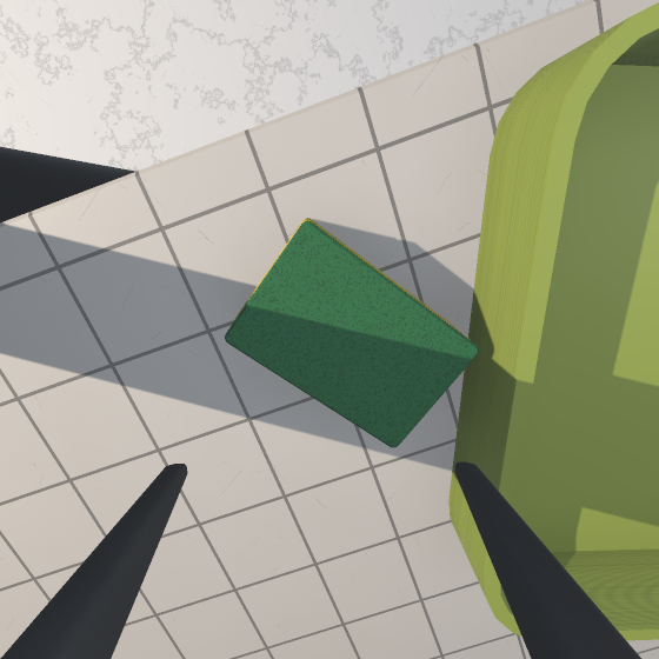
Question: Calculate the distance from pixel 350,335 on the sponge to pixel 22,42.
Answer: Approximately 96.9 centimeters

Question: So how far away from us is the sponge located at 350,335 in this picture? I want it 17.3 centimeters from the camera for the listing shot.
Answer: Approximately 17.5 centimeters

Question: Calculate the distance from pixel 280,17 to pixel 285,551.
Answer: Approximately 87.9 centimeters

